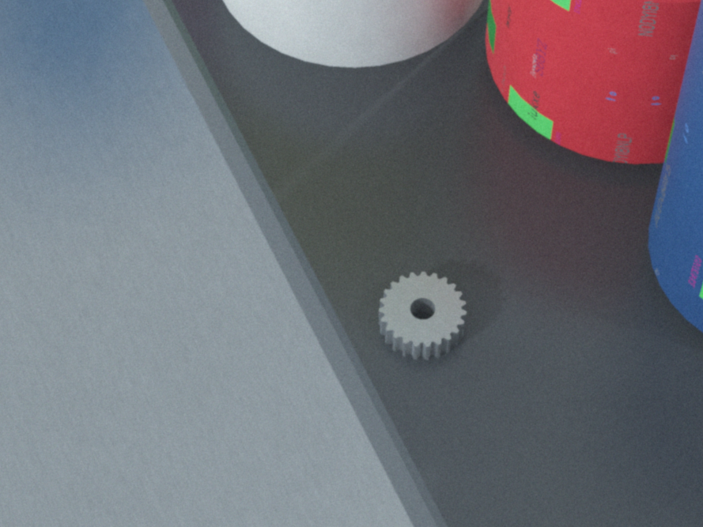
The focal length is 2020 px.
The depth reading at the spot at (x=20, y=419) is 130 cm.
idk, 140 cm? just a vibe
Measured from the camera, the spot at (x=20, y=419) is 130 cm away.
